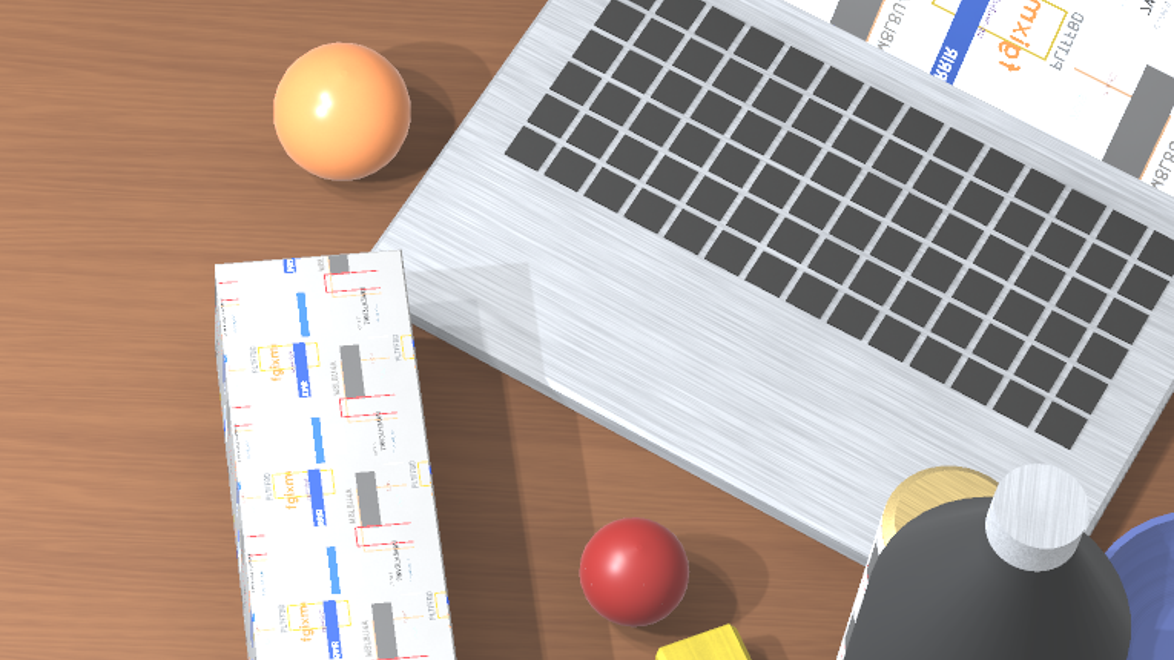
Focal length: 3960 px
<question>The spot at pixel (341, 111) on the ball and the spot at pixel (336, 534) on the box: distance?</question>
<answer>0.2 m</answer>
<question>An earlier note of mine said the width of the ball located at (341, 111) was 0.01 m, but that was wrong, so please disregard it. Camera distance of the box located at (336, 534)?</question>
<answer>1.5 m</answer>
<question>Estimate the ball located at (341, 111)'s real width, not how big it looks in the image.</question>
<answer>0.06 m</answer>
